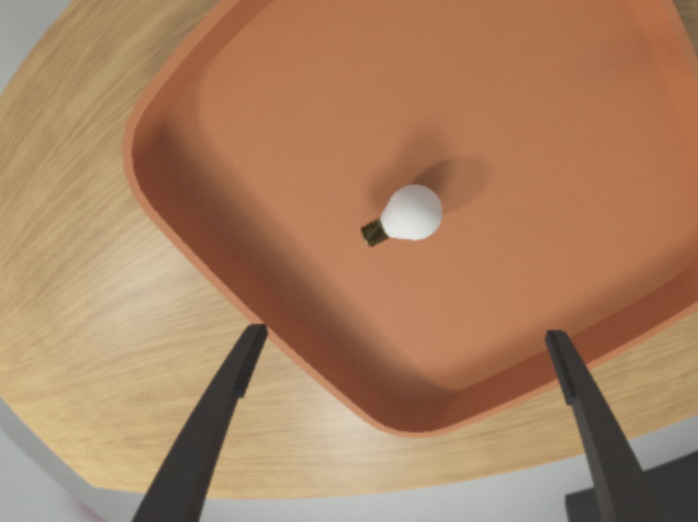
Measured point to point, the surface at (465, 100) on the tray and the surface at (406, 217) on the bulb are 7cm apart.
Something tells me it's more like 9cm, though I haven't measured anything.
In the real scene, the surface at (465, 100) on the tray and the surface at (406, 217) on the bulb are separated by 7cm, point to point.
